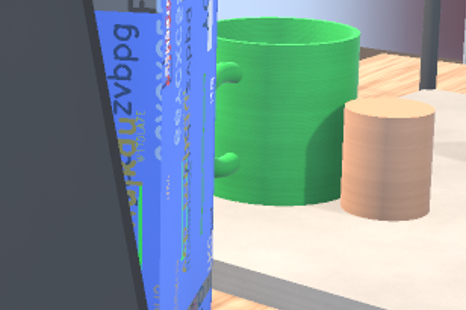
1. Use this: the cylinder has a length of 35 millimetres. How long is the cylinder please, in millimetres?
35 millimetres.
